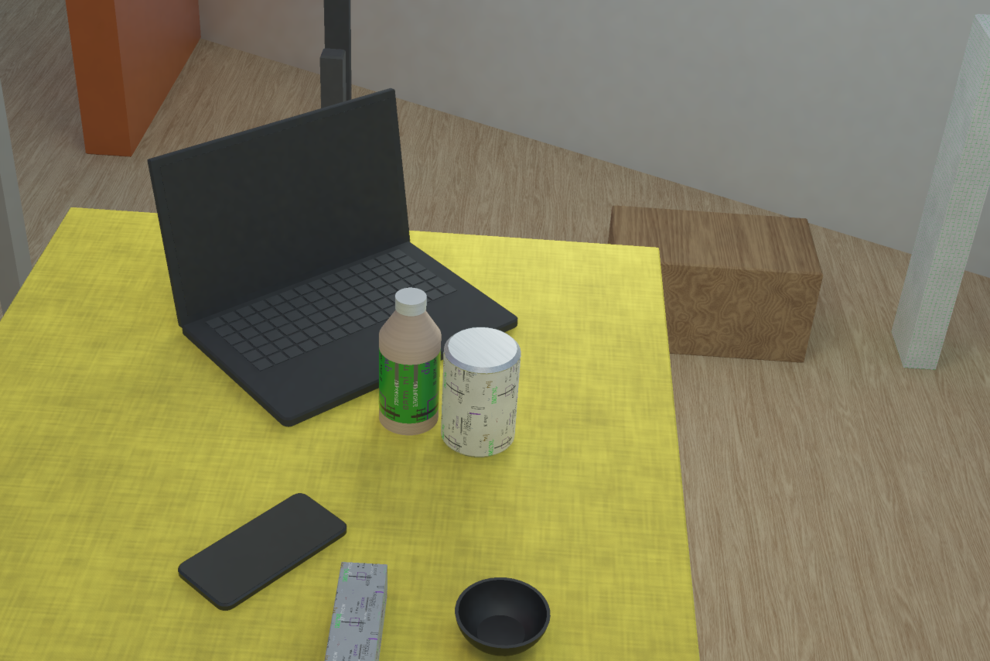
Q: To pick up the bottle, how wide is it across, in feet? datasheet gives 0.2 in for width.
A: That 0.2 in doesn't fit this picture. I'd estimate 0.2 feet.
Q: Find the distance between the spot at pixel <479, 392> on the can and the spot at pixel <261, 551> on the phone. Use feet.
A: 0.8 feet
